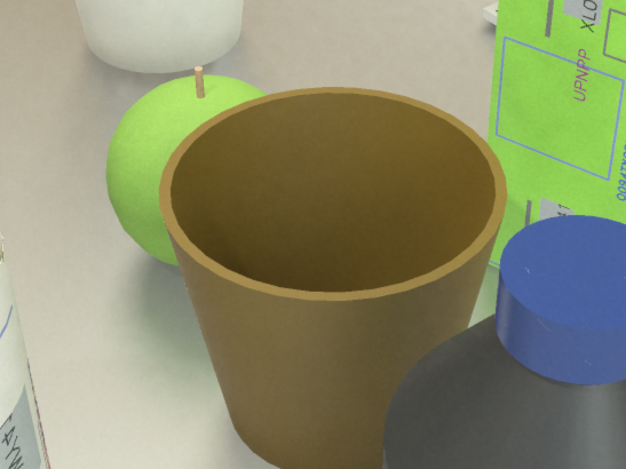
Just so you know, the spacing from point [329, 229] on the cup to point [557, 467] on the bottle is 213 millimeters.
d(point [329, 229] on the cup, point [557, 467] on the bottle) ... 213 millimeters
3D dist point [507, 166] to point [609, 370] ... 230 millimeters
